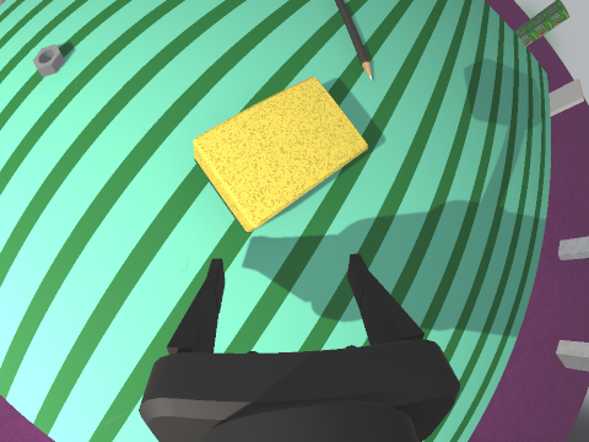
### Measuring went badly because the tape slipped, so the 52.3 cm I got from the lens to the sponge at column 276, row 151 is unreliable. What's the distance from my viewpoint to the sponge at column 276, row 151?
About 19 cm

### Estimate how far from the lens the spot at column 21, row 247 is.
About 15.6 cm

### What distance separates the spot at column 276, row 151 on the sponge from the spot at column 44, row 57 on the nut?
About 23.4 cm

